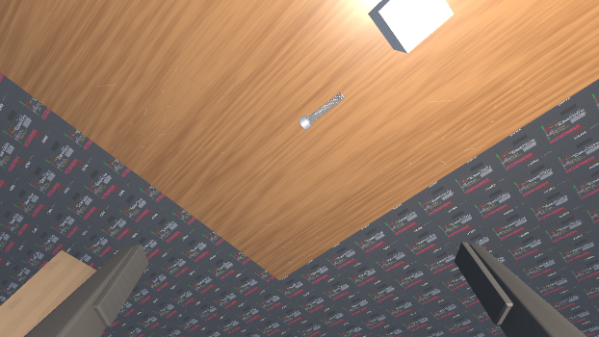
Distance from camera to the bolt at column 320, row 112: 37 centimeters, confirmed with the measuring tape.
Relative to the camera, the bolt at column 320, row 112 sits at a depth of 37 centimeters.
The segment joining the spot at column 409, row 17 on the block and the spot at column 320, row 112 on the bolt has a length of 14.8 centimeters.
